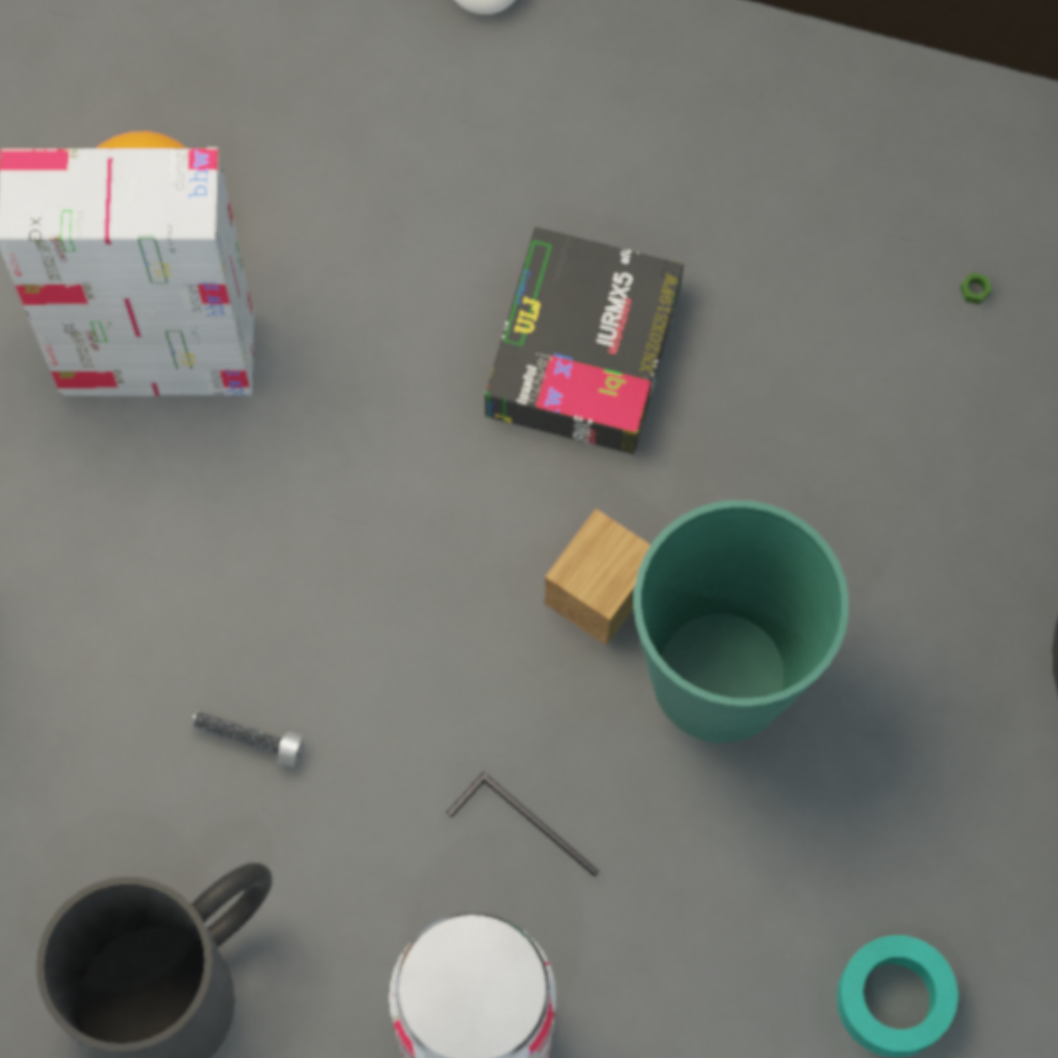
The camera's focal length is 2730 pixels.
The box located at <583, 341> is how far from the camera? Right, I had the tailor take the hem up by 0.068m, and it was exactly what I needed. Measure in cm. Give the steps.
Actual size ≈ 7.4 cm
Edge pixels: (507, 319), (660, 361)
Size in pixels = √((660 − 507)² + (361 − 319)²) = 159 px
Depth = focal length × actual size / size in pixels = 2730 × 7.4 / 159 = 127.1 cm
